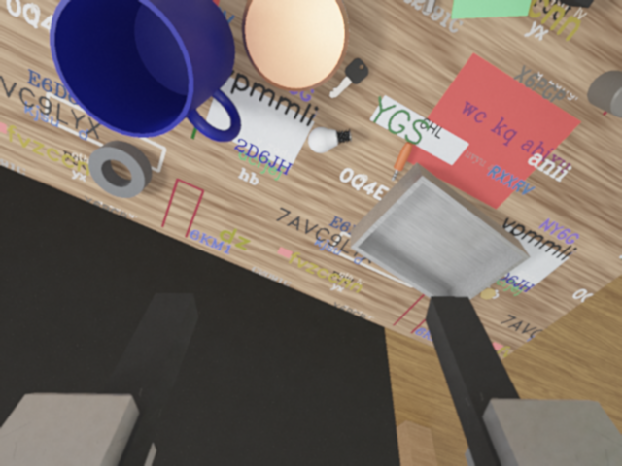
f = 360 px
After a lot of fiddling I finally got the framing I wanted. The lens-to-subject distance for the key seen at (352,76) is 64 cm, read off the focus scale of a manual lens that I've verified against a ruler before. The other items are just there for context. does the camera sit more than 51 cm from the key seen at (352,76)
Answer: Yes
